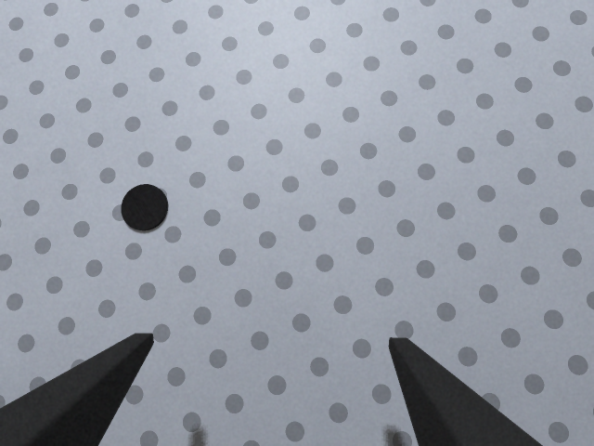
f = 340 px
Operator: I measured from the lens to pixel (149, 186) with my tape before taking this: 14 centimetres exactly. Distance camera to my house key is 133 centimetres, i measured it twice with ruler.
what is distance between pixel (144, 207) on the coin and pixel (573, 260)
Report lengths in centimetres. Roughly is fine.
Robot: 17 centimetres
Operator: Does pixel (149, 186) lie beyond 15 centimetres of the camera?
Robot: No
